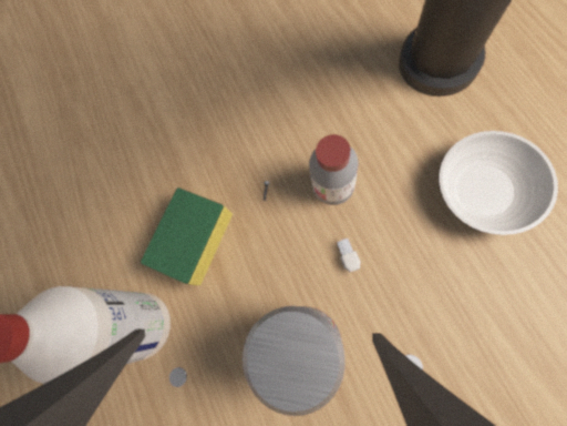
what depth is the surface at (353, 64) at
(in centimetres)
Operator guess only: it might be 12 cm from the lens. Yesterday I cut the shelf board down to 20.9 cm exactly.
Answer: 43.2 cm
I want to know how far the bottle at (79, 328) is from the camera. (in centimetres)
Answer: 25.7 cm
